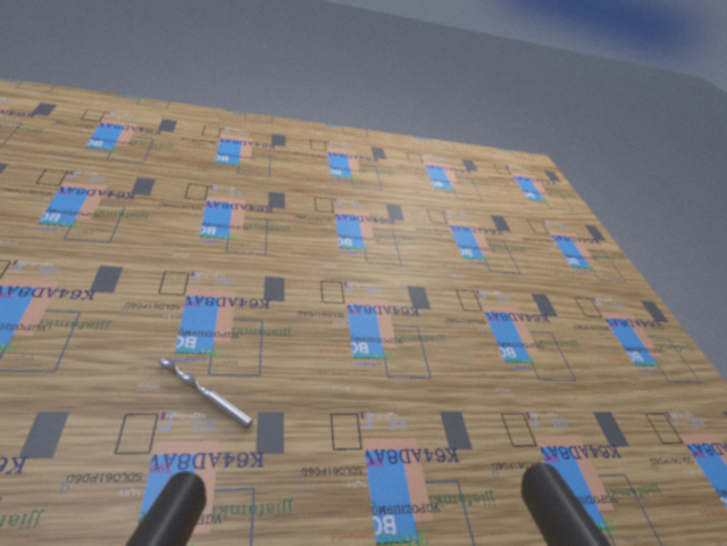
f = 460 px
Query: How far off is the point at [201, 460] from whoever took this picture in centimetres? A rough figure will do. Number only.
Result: 37
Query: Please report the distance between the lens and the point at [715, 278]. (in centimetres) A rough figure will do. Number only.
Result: 200
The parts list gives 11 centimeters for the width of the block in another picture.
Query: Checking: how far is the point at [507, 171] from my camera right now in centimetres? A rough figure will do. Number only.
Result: 87
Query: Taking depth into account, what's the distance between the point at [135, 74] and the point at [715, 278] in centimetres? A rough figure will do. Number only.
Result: 283
